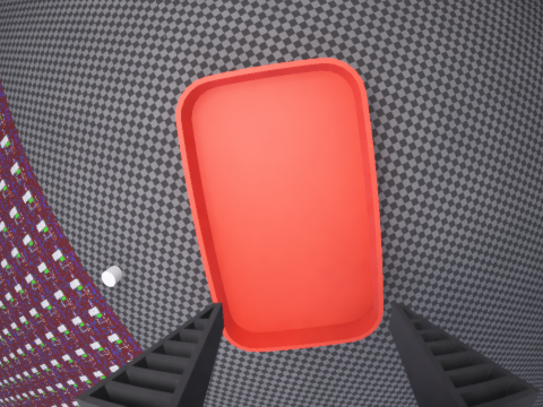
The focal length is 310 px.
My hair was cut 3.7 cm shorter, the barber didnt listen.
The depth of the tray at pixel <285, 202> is 34 cm.
